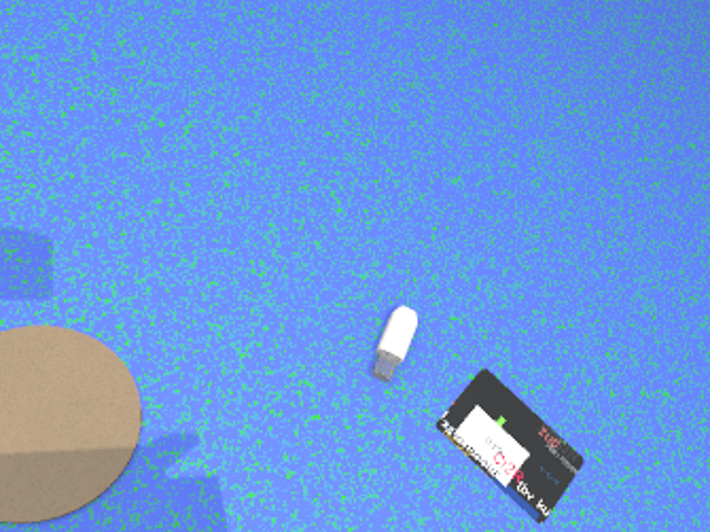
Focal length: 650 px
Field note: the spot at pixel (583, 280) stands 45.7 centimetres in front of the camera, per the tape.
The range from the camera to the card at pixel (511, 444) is 38.4 centimetres.
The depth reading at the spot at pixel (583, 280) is 45.7 centimetres.
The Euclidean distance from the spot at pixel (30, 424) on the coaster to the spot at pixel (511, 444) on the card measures 26.8 centimetres.
